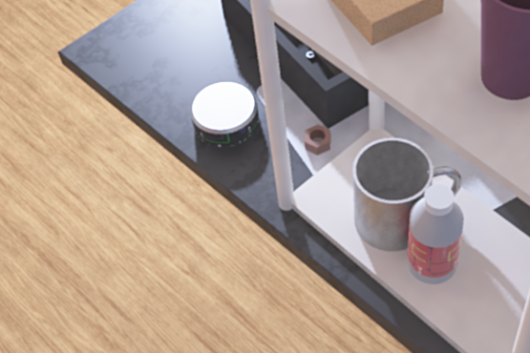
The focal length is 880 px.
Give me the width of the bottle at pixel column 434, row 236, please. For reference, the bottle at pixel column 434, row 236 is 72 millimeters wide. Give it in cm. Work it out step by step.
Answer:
True span ≈ 7.2 cm (your figure)
No estimate is needed, so the answer is 7.2 cm.
